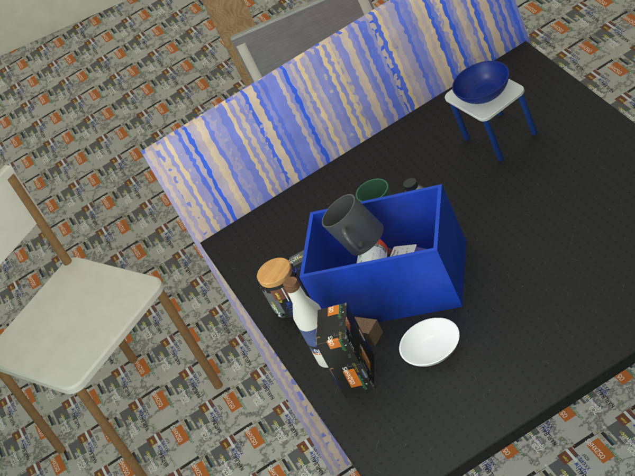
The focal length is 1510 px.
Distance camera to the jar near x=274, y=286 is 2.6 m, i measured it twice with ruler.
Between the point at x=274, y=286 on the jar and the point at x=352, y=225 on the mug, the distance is 0.2 m.
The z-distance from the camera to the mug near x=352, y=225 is 2.5 m.
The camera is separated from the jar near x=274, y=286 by 2.6 m.
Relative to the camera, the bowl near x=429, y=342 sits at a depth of 2.5 m.
